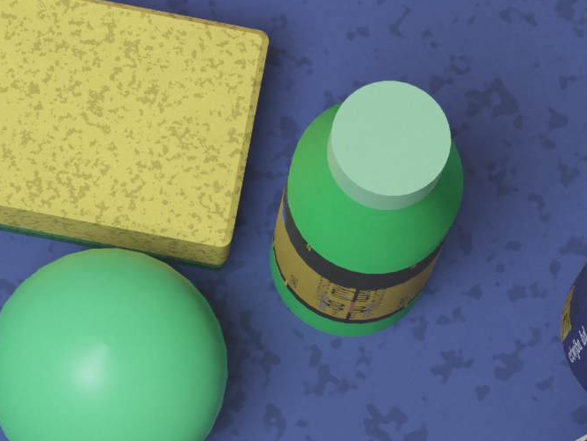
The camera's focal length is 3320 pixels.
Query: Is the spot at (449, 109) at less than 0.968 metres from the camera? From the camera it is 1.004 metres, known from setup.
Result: no
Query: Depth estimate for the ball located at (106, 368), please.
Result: That's 0.905 metres.
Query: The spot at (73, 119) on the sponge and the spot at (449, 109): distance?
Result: 0.118 metres
